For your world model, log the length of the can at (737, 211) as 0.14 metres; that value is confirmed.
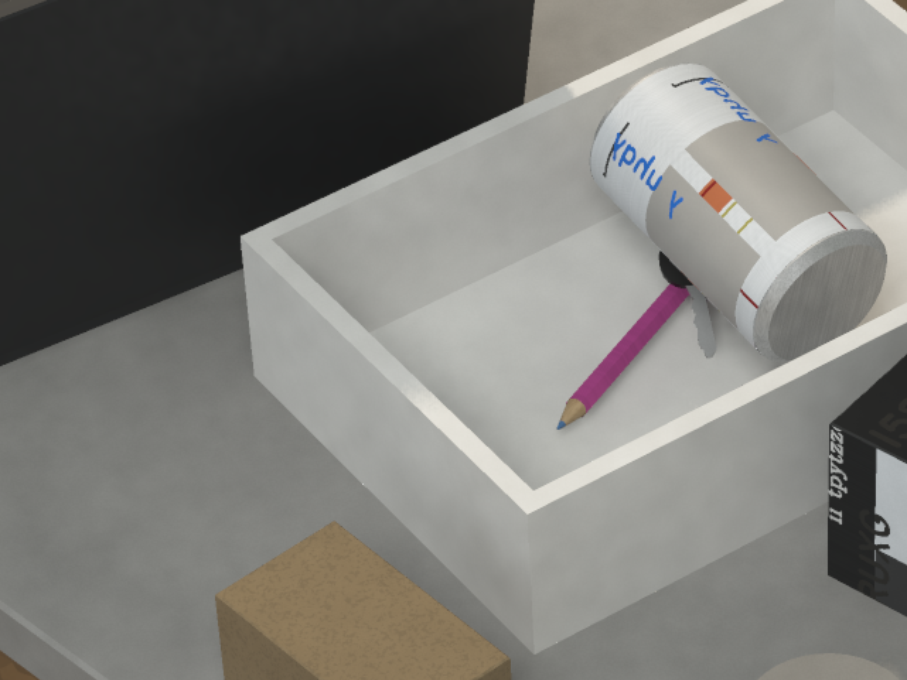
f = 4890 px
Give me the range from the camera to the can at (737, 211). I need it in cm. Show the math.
Physical size = 14.0 cm (your figure)
Endpoints: (620, 95), (853, 328)
Size in pixels = sqrt((853 - 620)^2 + (328 - 95)^2) = 330 px
Depth = focal length * physical size / size in pixels = 4890 * 14.0 / 330 = 207.5 cm
